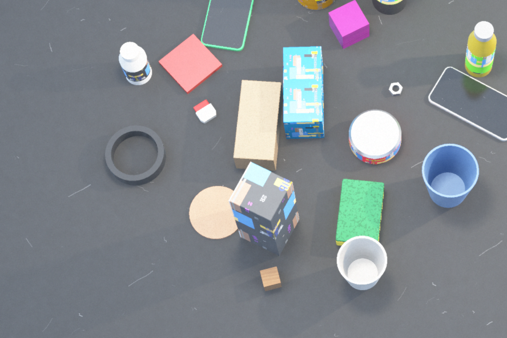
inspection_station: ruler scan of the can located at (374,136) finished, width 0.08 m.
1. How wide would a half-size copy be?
0.04 m
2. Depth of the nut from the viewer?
around 2.24 m
